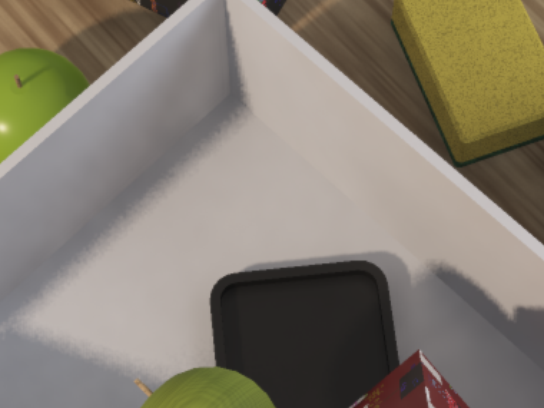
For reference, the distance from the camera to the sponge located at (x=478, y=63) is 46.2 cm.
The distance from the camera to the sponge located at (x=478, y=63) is 46.2 cm.
